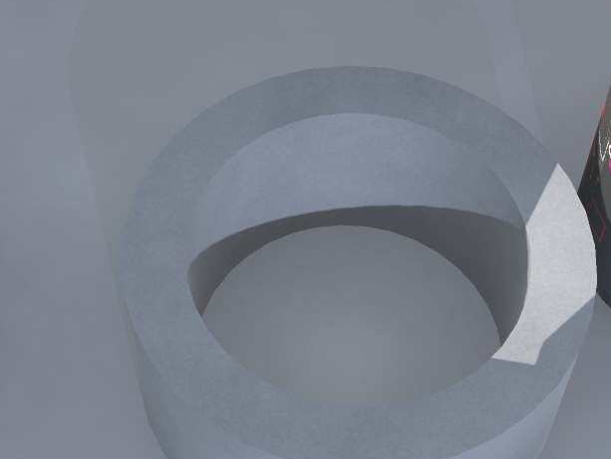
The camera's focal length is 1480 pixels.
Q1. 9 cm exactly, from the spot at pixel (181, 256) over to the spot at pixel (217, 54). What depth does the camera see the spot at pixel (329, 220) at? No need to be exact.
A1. approximately 32 cm

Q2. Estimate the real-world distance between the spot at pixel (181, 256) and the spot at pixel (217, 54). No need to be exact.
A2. 9 cm

